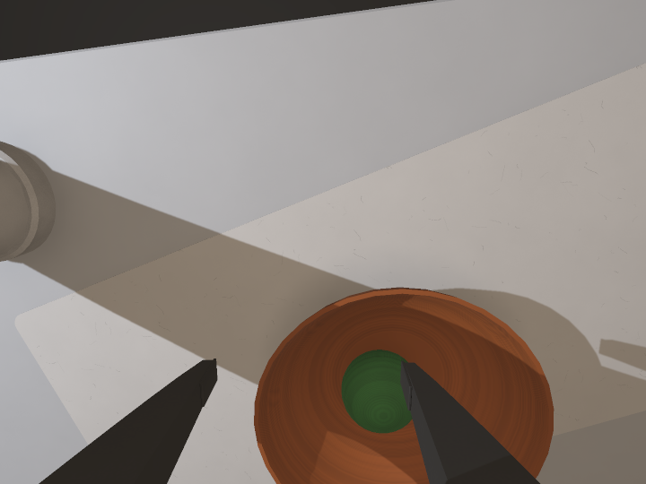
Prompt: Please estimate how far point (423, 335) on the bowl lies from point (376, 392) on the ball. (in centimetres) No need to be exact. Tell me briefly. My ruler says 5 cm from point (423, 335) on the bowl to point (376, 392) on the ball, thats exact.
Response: 5 cm, as you mentioned.

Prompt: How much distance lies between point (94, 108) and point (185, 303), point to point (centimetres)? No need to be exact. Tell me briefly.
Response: 12 cm

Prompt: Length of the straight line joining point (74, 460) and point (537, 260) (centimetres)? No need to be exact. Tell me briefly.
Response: It comes to 22 cm.

